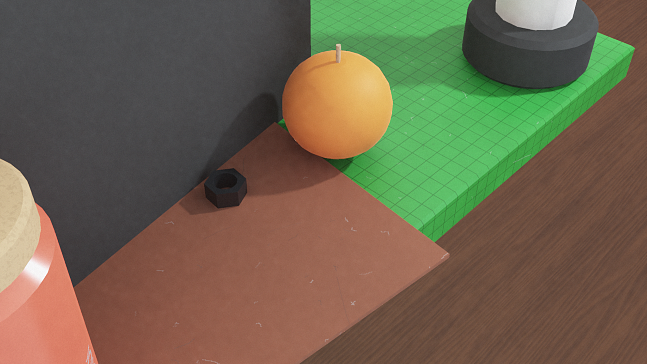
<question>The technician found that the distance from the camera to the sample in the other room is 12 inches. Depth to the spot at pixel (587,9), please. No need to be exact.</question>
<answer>Looks like 19 inches.</answer>
